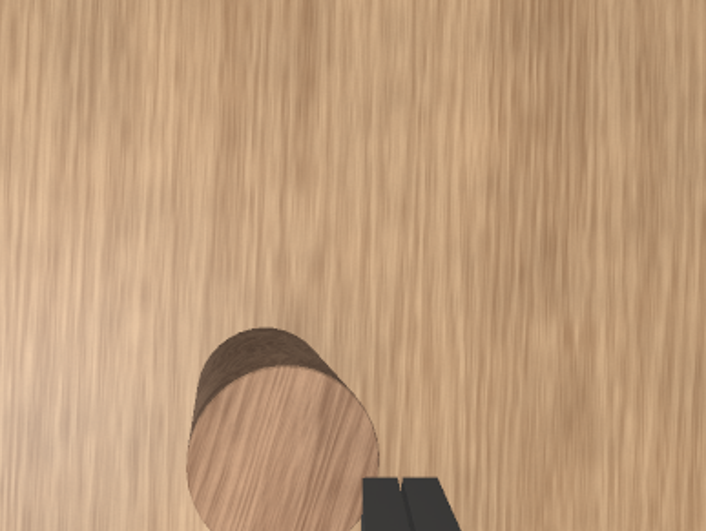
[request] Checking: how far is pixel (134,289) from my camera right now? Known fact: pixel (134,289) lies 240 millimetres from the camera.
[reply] 240 millimetres
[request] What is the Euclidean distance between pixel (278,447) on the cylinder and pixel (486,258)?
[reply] 136 millimetres
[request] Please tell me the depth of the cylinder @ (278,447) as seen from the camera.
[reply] 173 millimetres
